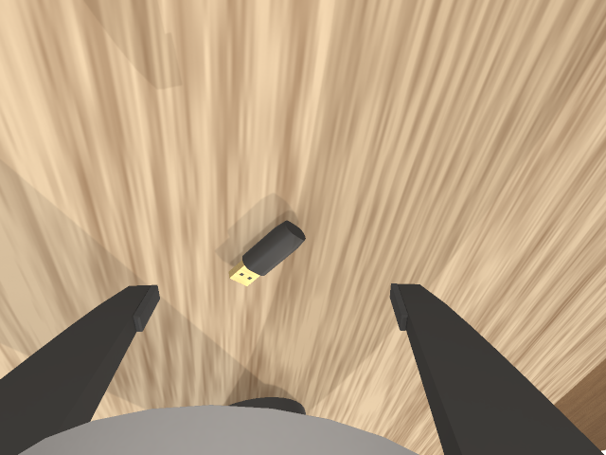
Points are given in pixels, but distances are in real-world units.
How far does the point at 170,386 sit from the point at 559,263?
I'd say 271 mm.
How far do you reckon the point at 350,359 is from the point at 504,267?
It comes to 124 mm.
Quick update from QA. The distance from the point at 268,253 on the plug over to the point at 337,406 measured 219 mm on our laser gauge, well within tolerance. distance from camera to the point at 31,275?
The camera is 190 mm from the point at 31,275.
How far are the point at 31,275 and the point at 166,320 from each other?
It comes to 70 mm.
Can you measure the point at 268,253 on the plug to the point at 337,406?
That's given as 219 mm.
